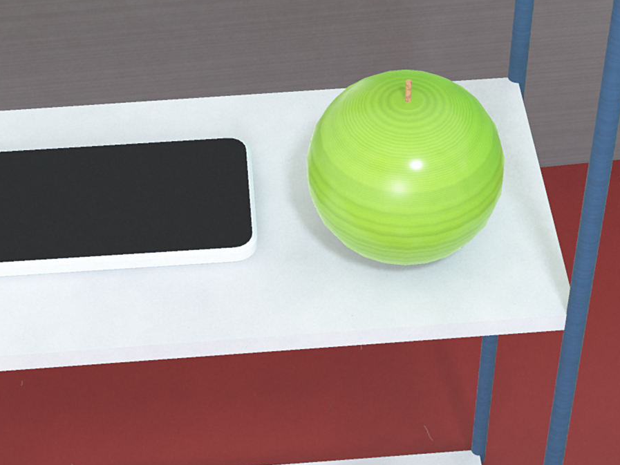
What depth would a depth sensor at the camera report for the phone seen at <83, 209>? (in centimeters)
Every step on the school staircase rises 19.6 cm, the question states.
~76.3 cm
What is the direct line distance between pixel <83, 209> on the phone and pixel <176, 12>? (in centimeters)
~35.1 cm
